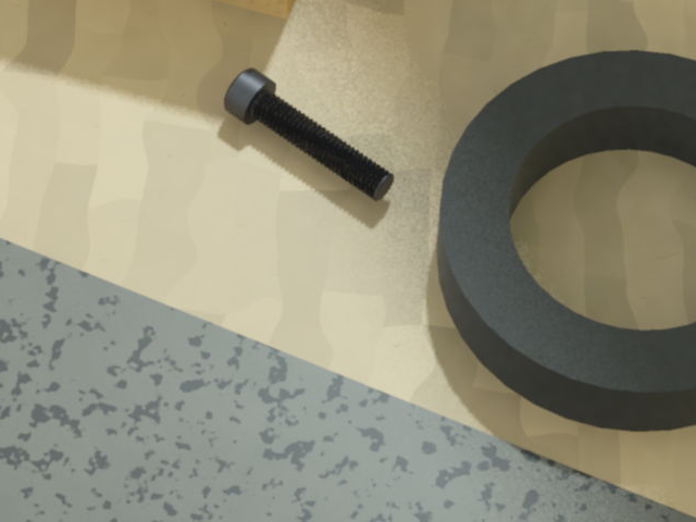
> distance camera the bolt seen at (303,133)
About 89 cm from the camera.
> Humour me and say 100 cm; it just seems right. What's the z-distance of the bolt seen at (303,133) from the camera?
Roughly 89 cm from the viewpoint.
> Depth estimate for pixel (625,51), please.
That's 89.2 cm.
